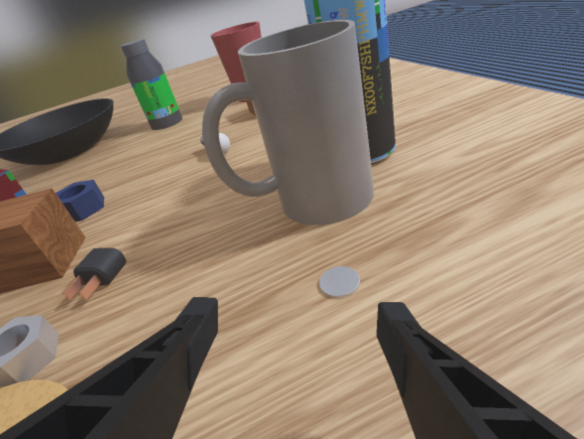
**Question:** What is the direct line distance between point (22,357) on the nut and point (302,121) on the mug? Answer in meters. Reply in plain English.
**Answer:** About 0.191m.

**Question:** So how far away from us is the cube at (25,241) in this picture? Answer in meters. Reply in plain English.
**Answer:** I'd estimate 0.247m.

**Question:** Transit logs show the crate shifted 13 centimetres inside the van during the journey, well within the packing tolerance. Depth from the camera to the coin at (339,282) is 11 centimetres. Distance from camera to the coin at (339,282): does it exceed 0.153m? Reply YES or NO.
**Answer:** NO

